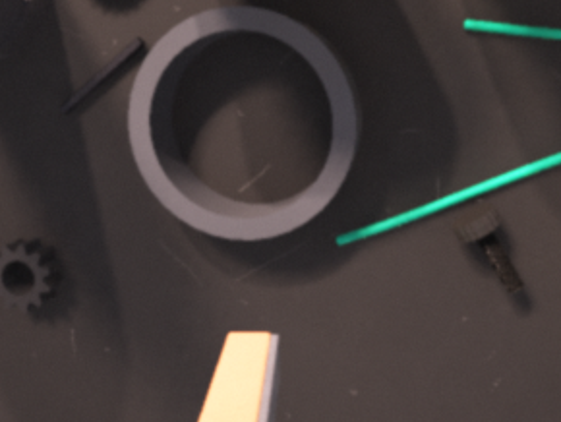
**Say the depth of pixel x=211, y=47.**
That's 268mm.

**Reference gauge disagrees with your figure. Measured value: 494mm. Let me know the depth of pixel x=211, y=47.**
The depth is 494mm.

